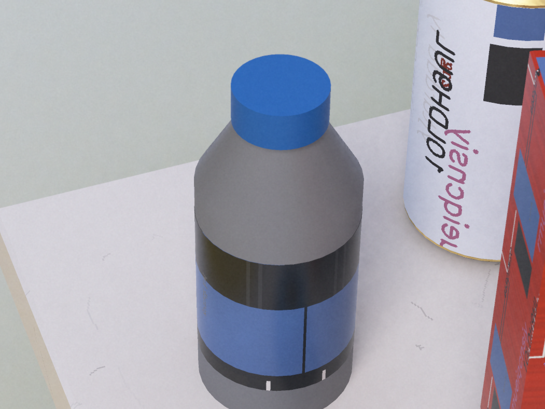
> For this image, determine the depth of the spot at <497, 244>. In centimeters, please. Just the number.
62.7
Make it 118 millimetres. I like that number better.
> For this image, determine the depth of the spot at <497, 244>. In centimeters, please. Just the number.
62.7
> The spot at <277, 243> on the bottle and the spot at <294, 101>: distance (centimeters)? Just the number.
4.5
